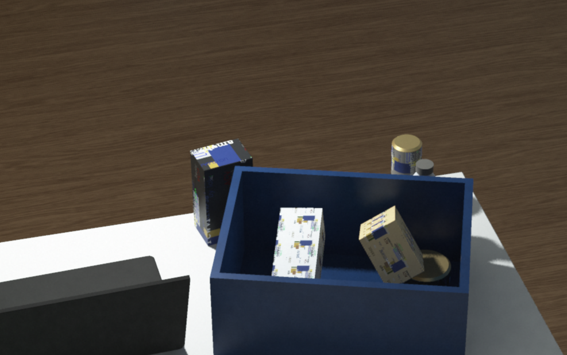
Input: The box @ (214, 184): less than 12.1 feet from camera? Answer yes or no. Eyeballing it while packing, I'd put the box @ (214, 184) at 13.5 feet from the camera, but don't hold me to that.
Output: Yes.
